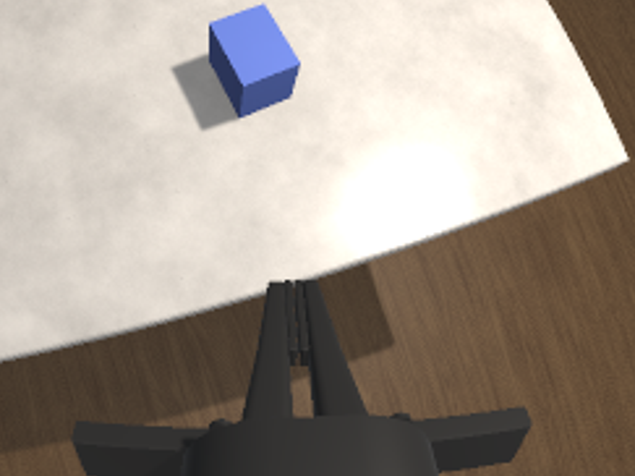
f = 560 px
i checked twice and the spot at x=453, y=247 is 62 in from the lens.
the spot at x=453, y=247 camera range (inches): 62
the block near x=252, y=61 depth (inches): 21
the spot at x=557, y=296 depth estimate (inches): 63
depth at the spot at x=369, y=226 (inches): 23
